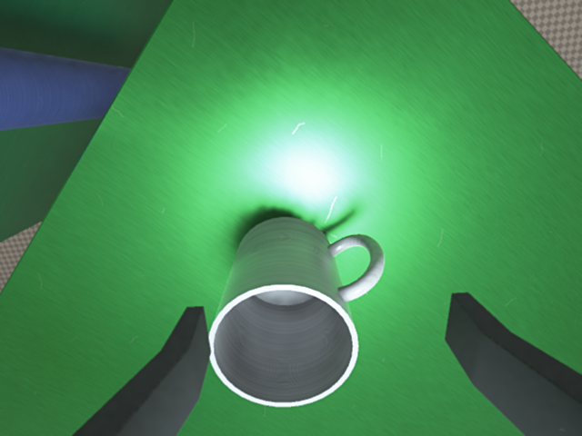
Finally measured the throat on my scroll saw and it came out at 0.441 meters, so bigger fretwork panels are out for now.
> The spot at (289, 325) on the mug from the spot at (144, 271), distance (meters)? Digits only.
0.143
